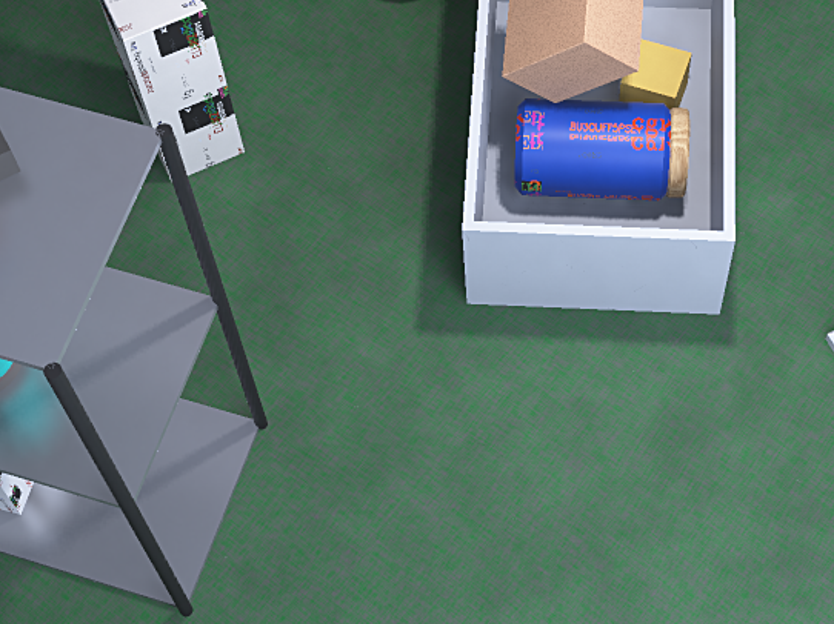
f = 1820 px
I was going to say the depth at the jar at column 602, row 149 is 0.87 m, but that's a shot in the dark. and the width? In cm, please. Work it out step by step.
Depth ≈ 143.7 cm
Edge pixels: (600, 196), (604, 101)
Apparent size = √((604 − 600)² + (196 − 101)²) = 95 px
Real size = depth × apparent size ÷ focal length = 143.7 × 95 ÷ 1820 = 7.5 cm
